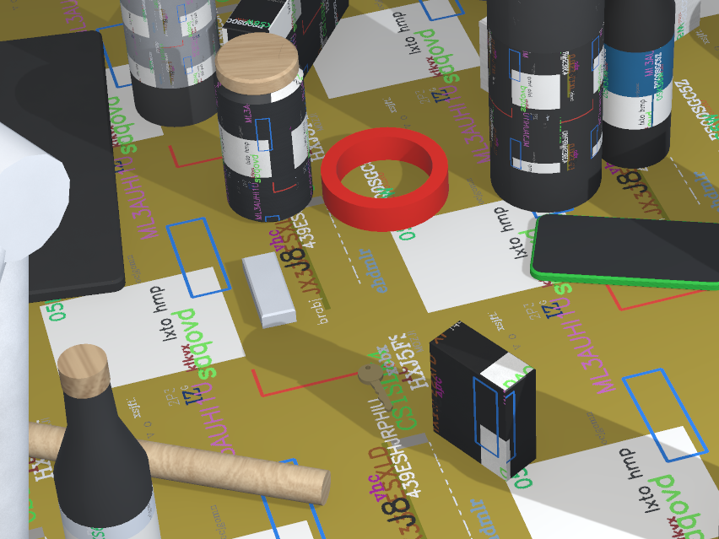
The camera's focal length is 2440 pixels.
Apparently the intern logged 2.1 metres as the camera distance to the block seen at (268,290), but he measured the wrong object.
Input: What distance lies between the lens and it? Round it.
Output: 1.8 metres
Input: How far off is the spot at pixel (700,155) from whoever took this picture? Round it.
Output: 1.9 metres
